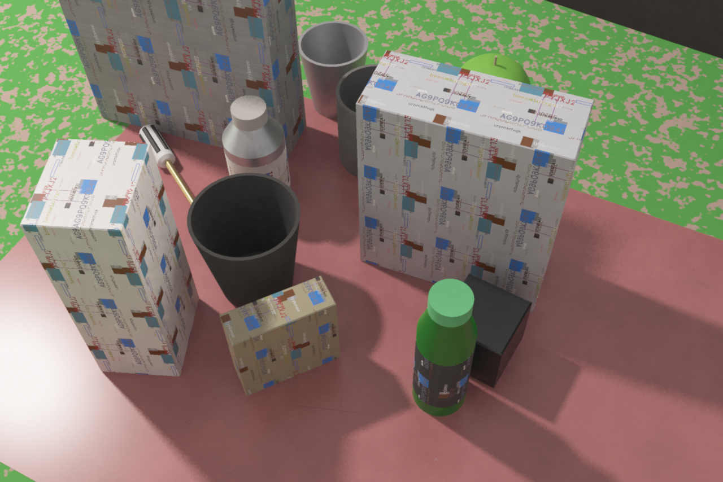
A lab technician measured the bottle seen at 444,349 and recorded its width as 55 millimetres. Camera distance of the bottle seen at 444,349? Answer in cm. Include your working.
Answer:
Real span ~ 5.5 cm (from the question)
Edge pixels: (415, 343), (473, 351)
Span in the image = sqrt((473 - 415)**2 + (351 - 343)**2) = 59 px
Focal length ~ 810 px
Distance = focal length * real span / span in the image = 810 * 5.5 / 59 = 75.5 cm
